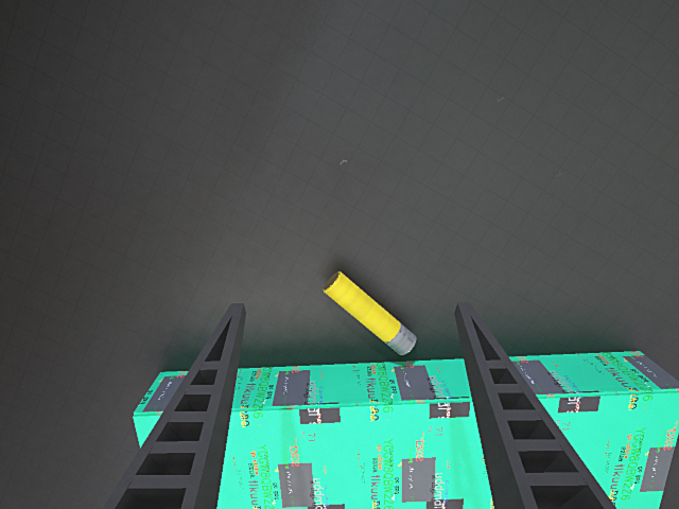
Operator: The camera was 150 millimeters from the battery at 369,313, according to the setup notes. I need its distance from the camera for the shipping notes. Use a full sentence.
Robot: Along the camera's viewing axis, the battery at 369,313 is 150 millimeters out.
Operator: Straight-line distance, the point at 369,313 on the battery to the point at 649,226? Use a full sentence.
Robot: The point at 369,313 on the battery and the point at 649,226 are 105 millimeters apart.
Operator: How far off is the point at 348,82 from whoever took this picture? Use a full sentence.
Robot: Measured from the camera, the point at 348,82 is 134 millimeters away.
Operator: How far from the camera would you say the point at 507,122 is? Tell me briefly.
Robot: The scene depth at the point at 507,122 is 139 millimeters.
